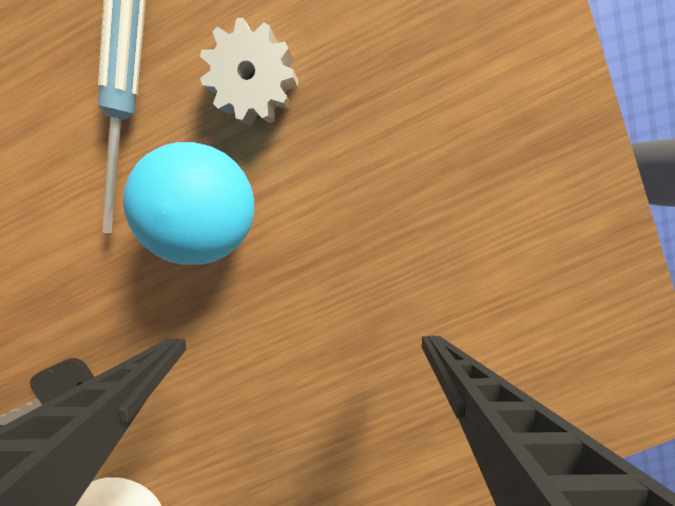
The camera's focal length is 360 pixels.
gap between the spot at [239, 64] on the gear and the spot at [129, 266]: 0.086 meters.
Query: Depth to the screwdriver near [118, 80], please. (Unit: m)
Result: 0.118
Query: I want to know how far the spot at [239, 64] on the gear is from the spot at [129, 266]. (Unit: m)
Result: 0.086
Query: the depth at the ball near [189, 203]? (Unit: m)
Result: 0.099
